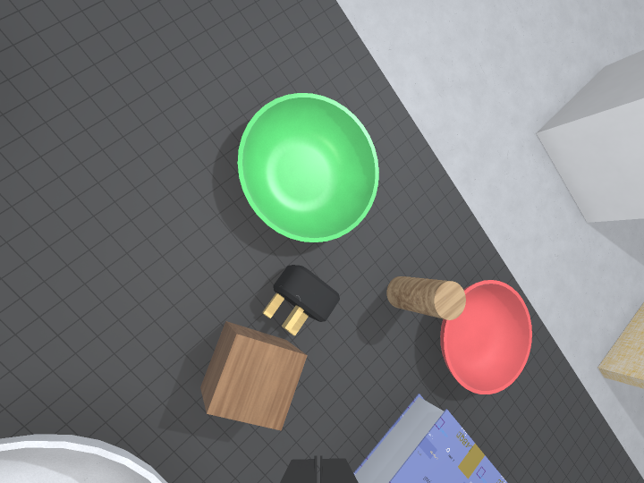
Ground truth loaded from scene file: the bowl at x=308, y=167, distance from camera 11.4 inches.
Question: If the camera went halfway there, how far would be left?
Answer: 5.7 inches.

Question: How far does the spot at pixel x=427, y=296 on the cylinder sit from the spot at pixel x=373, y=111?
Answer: About 6 inches.

